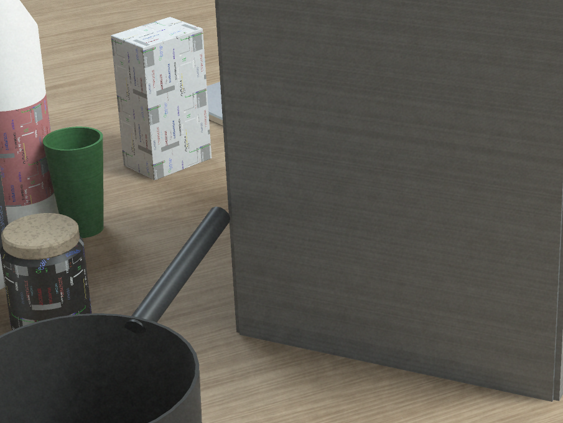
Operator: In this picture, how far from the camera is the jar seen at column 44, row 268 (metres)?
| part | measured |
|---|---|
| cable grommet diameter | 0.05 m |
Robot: 1.45
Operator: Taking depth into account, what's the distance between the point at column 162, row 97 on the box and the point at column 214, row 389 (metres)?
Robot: 0.5
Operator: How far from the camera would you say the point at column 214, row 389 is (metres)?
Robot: 1.4
